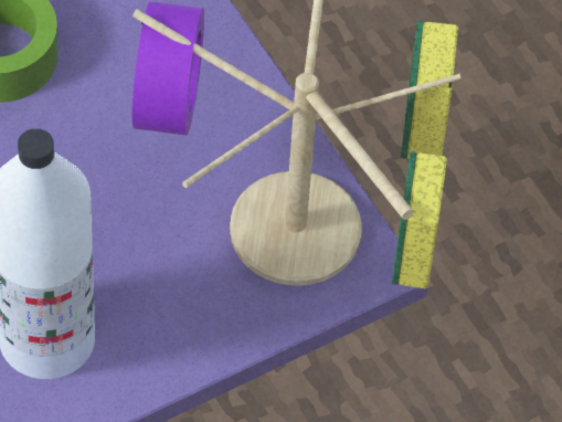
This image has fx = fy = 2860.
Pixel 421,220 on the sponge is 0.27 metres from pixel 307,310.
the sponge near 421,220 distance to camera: 2.43 metres
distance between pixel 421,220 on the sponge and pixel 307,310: 0.27 metres
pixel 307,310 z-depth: 2.67 metres
